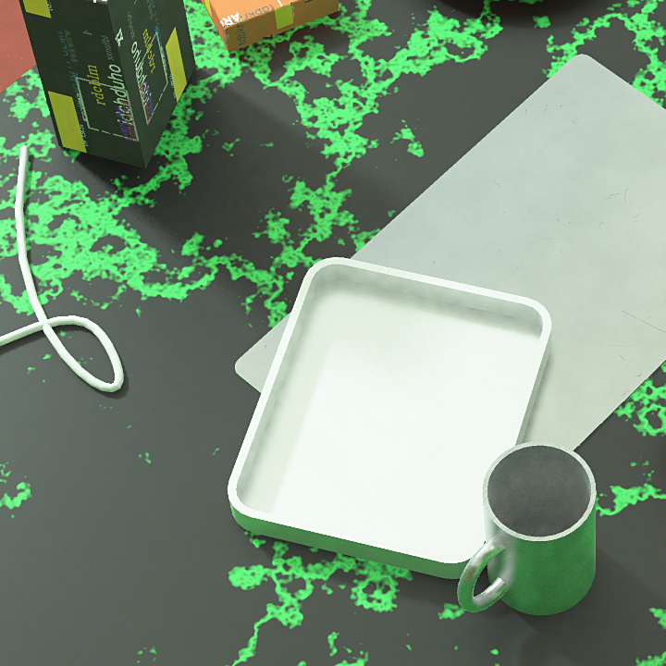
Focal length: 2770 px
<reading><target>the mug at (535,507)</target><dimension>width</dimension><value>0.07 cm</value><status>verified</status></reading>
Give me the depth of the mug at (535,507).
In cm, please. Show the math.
0.07 cm can't be right, so I'll go by the picture.
Actual size: about 6.8 cm
Edge pixels: (485, 525), (595, 530)
Size in pixels = sqrt((595 - 485)^2 + (530 - 525)^2) = 110 px
Depth = focal length * actual size / size in pixels = 2770 * 6.8 / 110 = 171.2 cm
